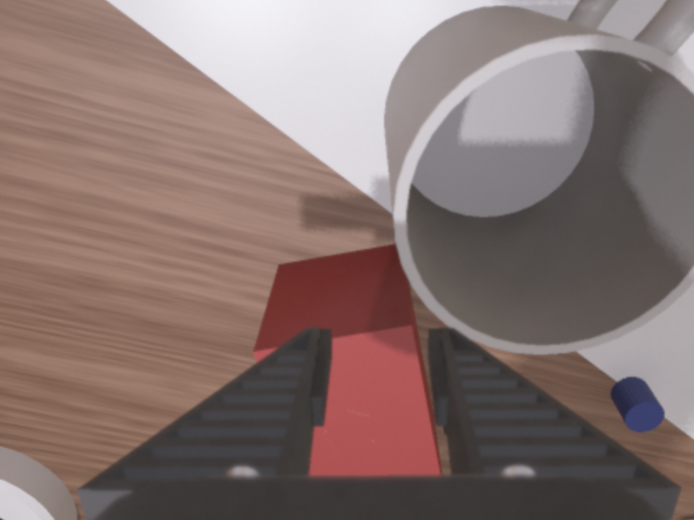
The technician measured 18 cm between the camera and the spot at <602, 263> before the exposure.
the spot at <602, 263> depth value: 18 cm
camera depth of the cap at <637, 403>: 26.3 cm
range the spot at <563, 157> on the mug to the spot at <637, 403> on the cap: 12.1 cm
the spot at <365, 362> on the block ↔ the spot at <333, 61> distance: 10.9 cm
